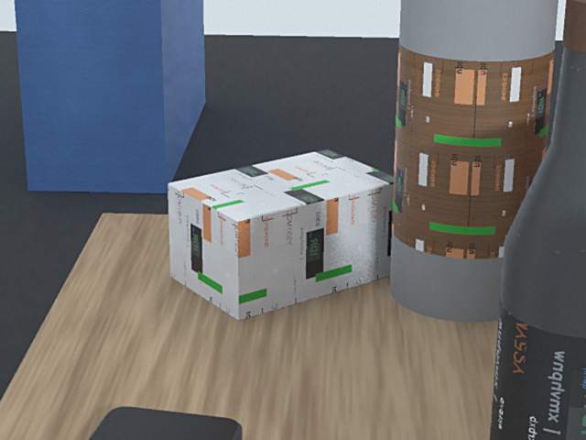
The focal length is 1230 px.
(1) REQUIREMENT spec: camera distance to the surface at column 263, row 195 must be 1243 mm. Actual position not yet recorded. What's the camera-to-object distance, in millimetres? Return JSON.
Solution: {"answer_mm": 731}
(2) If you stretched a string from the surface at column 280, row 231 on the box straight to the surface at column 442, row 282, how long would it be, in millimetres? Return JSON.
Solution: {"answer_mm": 98}
